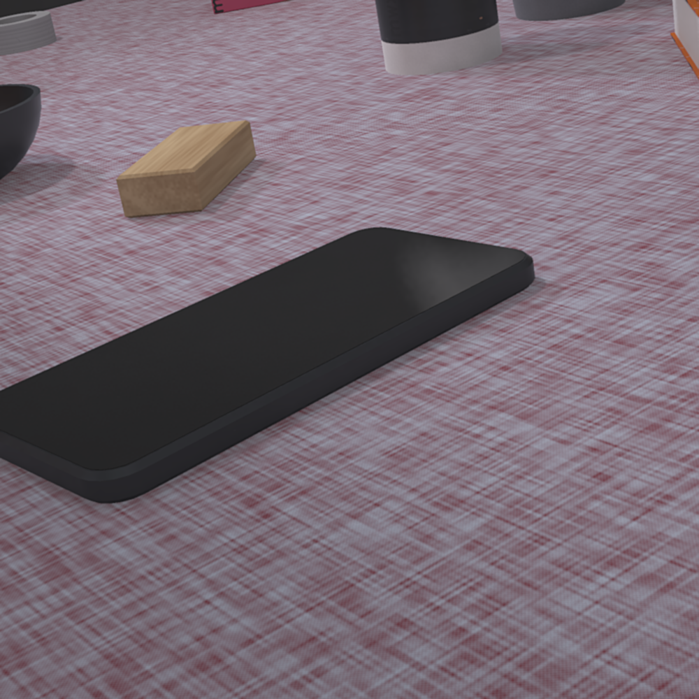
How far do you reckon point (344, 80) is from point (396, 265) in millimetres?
about 304 mm
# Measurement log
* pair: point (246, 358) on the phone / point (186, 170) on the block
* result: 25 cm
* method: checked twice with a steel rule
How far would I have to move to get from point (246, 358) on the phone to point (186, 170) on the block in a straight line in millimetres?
250 mm
